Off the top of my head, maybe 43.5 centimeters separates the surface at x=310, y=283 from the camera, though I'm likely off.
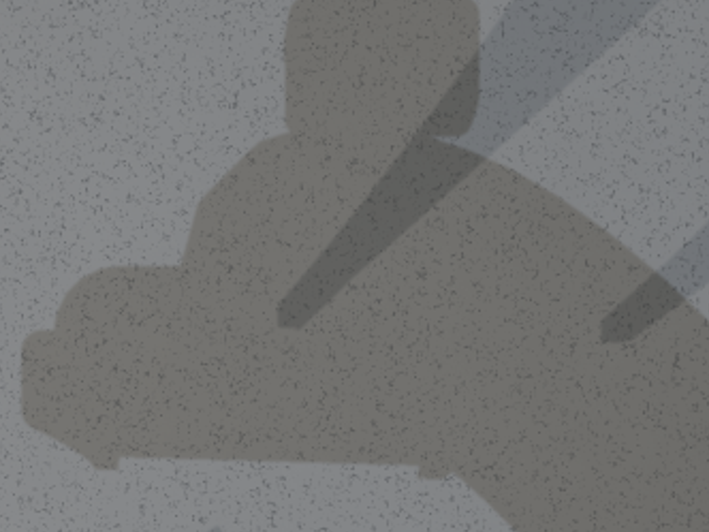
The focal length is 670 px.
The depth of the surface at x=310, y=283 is 20.3 centimeters.
